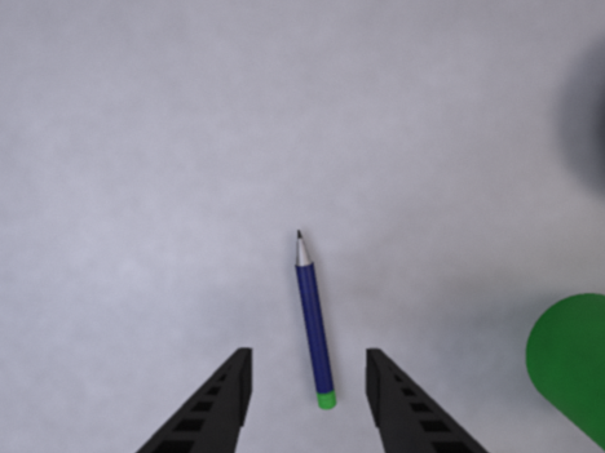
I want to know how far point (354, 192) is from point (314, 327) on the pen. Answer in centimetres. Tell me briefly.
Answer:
My estimate is 7.3 centimeters.
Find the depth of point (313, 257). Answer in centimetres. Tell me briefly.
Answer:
I'd say 22.4 centimeters.
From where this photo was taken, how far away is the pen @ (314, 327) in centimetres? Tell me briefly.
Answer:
Around 21.8 centimeters.
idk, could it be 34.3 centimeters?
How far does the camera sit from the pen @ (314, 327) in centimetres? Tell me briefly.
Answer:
Depth: 21.8 centimeters.
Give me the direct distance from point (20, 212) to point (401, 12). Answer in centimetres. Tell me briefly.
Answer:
I'd say 22.2 centimeters.
